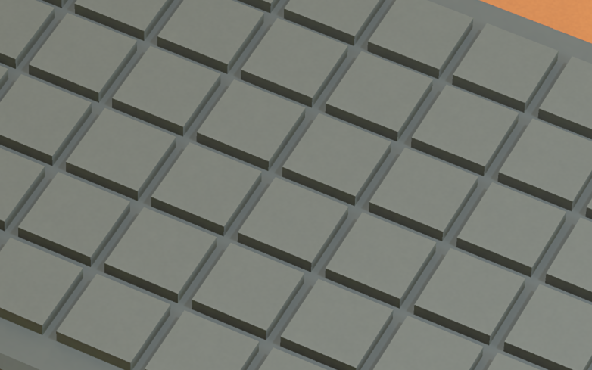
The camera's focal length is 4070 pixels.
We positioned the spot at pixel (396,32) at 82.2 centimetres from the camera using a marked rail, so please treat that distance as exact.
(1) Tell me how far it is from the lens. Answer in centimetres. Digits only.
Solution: 82.2
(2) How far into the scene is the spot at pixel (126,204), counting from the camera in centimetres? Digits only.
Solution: 79
